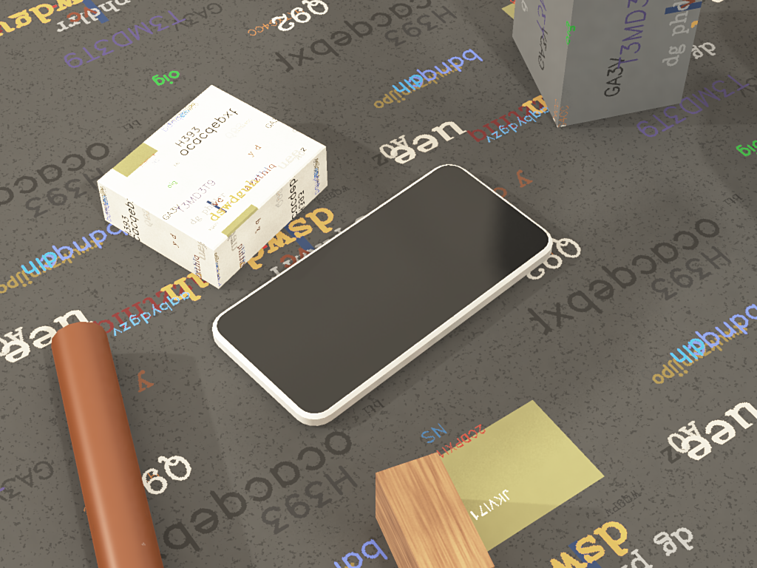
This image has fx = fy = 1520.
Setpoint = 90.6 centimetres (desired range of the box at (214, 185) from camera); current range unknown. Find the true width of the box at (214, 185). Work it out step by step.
Depth ≈ 73.7 cm
Opposite edges: (147, 245), (278, 120)
Apparent span = √((278 − 147)² + (245 − 120)²) = 181 px
Actual span = depth × apparent span / focal length = 73.7 × 181 / 1520 = 8.8 cm
